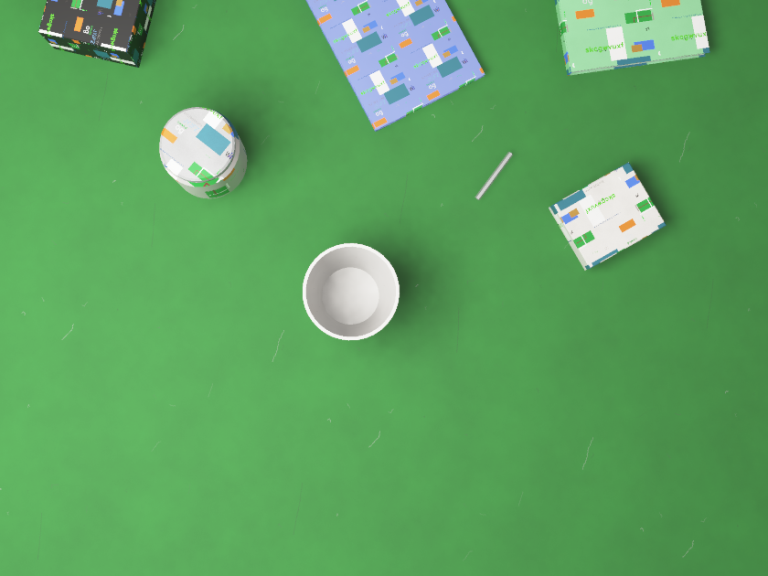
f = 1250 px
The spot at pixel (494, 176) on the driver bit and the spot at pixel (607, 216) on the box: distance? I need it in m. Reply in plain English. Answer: The distance from the spot at pixel (494, 176) on the driver bit to the spot at pixel (607, 216) on the box is 0.12m.
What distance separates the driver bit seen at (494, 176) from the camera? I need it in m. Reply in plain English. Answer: The driver bit seen at (494, 176) is at a depth of 1.24m.
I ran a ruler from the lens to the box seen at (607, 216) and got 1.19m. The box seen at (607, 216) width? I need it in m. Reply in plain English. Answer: For the box seen at (607, 216), the width is 0.09m.
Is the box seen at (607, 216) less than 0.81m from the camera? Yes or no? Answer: No.
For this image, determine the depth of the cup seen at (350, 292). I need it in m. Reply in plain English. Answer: The range from the camera to the cup seen at (350, 292) is 1.2m.
